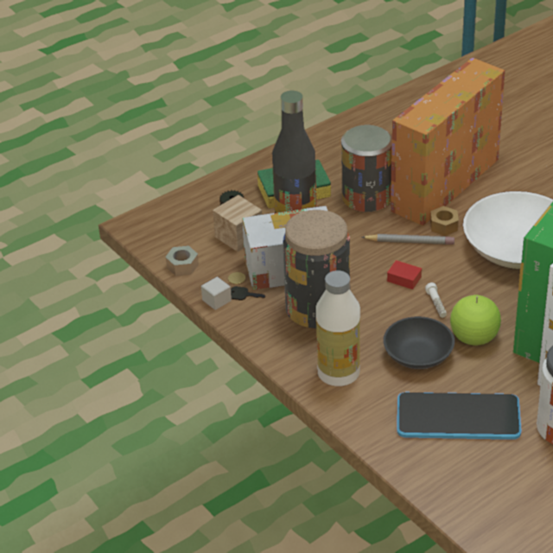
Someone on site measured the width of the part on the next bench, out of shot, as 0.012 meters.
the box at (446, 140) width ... 0.23 meters.
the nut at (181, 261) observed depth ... 2.08 meters.
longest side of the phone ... 0.15 meters.
